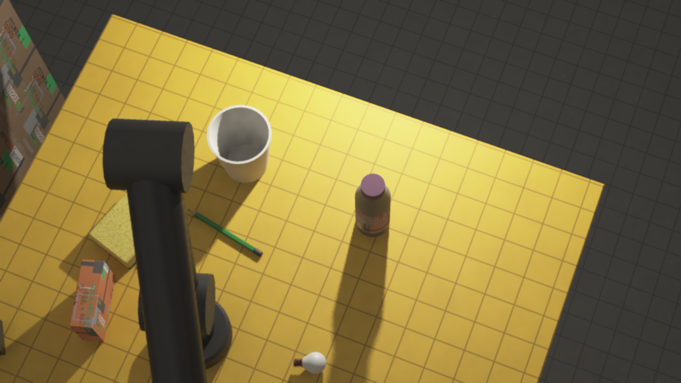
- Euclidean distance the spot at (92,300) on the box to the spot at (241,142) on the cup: 0.3 metres.
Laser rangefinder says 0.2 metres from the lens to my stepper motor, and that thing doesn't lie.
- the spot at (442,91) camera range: 2.3 metres.
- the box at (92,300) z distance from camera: 1.4 metres.
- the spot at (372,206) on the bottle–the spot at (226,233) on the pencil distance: 0.2 metres.
